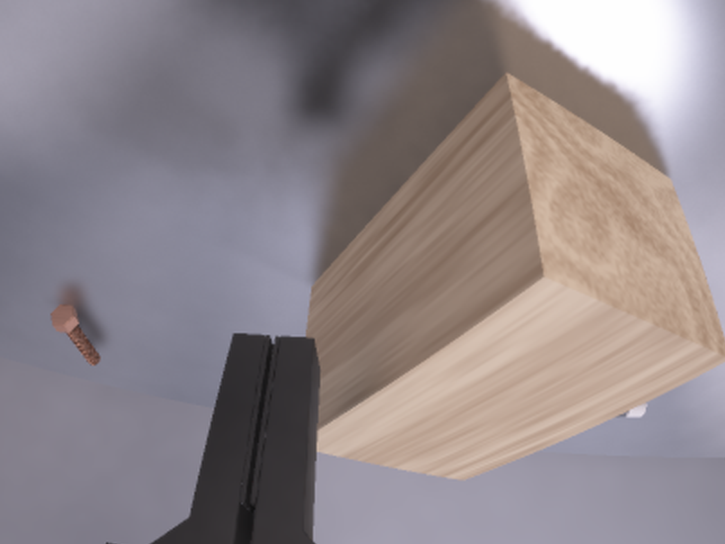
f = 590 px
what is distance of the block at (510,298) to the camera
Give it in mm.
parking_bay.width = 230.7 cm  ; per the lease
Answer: 89mm.
